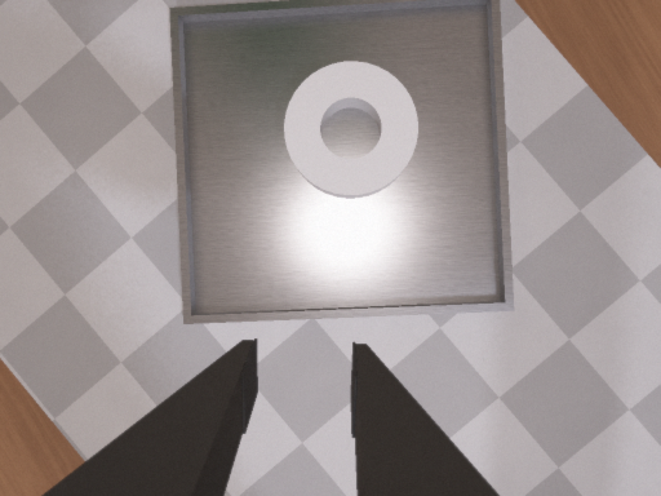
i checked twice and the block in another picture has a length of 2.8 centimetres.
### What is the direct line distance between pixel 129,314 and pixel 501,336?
About 21.1 centimetres

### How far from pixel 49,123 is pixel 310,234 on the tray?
About 16.4 centimetres

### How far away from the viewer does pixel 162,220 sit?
About 28.9 centimetres

